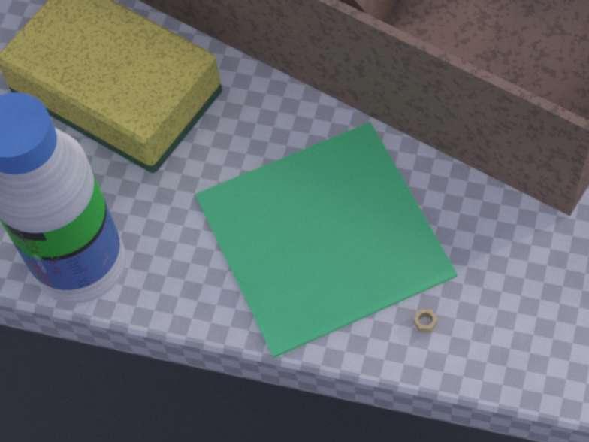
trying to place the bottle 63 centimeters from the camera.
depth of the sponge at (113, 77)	60 centimeters
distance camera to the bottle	51 centimeters
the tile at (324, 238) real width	9 centimeters
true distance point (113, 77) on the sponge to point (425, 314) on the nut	19 centimeters
